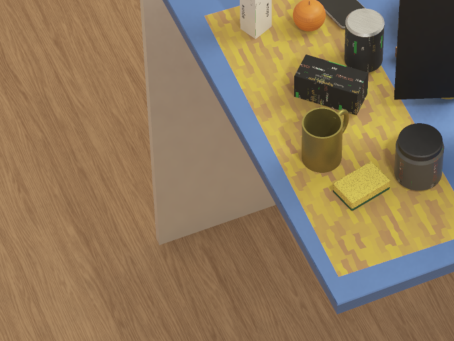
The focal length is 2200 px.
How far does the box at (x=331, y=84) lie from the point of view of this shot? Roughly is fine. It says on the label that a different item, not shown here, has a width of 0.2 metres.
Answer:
4.1 metres.
